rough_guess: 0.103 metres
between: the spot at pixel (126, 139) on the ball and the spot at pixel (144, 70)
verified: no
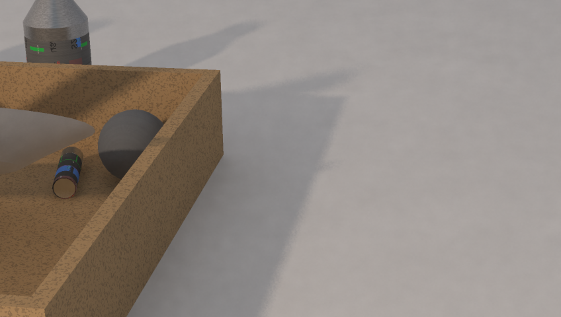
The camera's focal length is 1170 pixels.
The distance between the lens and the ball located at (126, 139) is 0.898 metres.
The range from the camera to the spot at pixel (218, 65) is 1.222 metres.
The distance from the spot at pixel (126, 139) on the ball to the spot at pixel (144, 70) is 0.089 metres.
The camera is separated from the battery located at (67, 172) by 0.905 metres.
